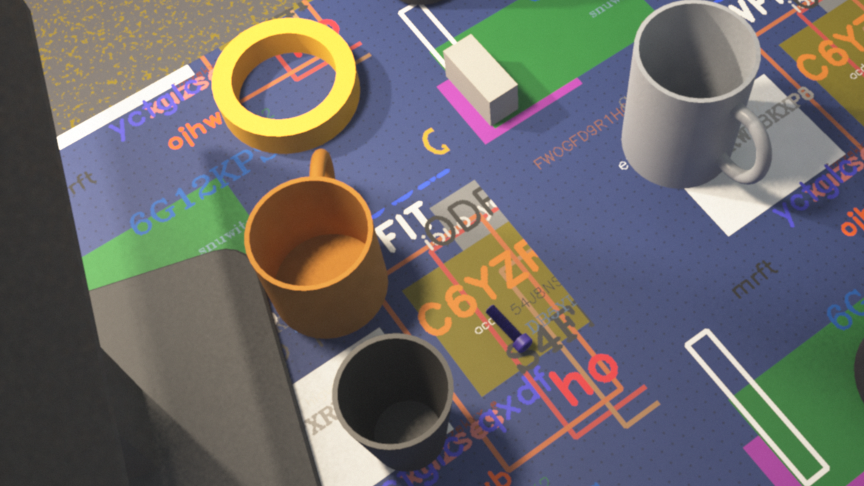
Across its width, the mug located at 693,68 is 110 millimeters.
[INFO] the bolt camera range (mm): 964
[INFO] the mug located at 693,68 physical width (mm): 110
